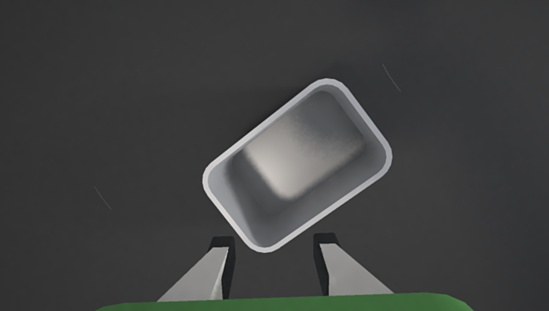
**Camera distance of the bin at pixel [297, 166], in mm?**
Approximately 302 millimetres.

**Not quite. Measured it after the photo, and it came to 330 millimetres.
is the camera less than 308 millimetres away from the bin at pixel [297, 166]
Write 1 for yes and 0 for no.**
0

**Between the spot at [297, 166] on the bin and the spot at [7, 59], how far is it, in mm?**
I get 343 millimetres.

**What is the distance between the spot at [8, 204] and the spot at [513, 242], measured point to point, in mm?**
566 millimetres

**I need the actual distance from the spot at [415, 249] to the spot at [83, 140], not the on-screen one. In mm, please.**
I get 383 millimetres.

